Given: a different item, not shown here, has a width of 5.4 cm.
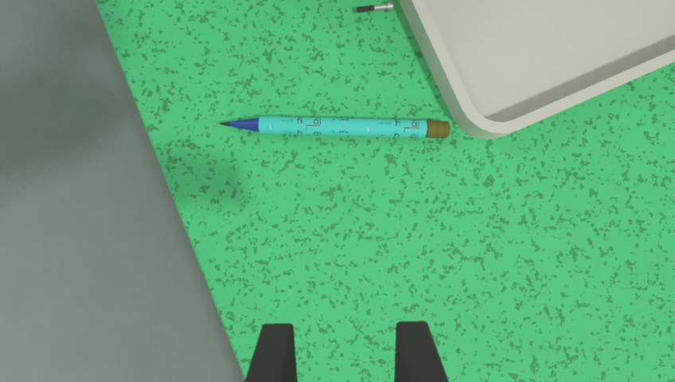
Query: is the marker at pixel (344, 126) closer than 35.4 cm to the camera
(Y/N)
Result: Y
